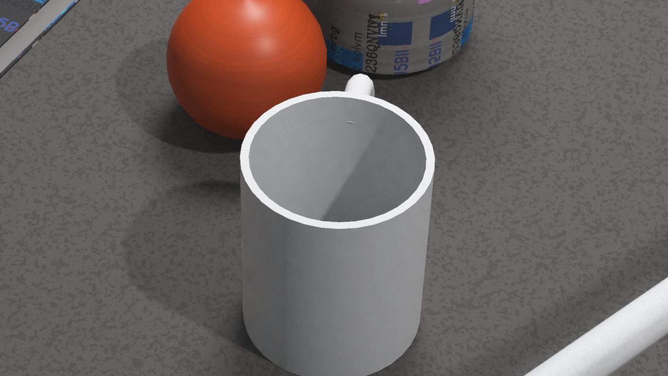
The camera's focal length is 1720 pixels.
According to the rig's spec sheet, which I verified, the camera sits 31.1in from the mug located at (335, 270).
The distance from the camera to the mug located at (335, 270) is 31.1in.
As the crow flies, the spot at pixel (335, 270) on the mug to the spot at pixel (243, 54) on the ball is 6.4in.
